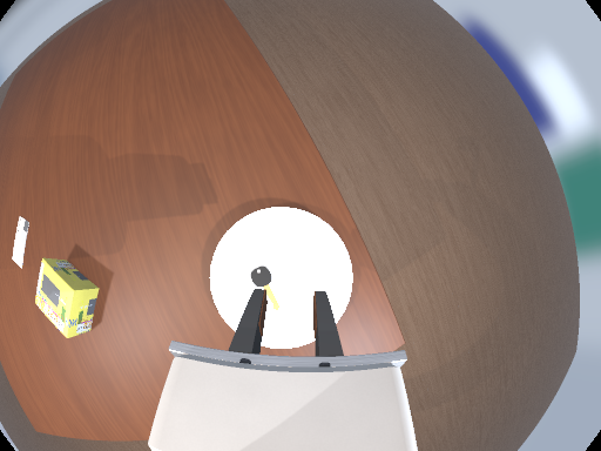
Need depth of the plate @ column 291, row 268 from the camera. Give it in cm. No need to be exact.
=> 24 cm from the camera.
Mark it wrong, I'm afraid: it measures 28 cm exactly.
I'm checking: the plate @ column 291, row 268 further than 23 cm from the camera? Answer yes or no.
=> yes
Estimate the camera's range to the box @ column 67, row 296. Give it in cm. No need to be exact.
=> That's 17 cm.
